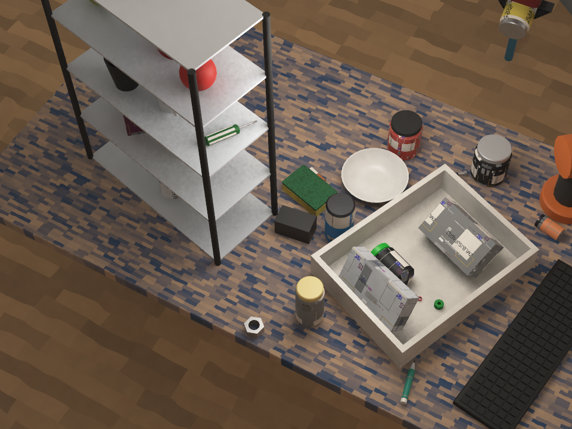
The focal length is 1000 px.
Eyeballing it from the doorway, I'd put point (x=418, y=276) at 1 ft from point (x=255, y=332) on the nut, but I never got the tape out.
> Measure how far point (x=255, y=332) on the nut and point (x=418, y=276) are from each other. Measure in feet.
1.3
